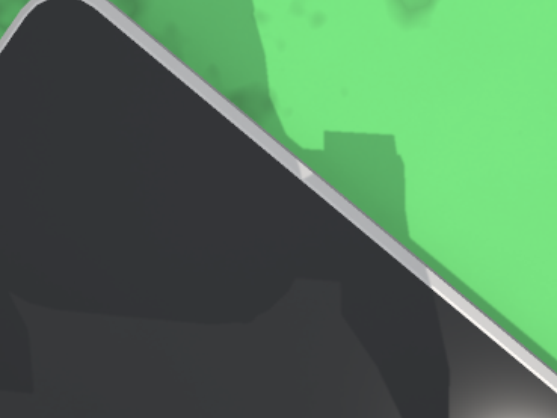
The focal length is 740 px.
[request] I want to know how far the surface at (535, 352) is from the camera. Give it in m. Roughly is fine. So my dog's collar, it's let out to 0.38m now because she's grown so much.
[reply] 0.13m, roughly.
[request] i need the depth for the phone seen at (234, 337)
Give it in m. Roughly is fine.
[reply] Looks like 0.12m.
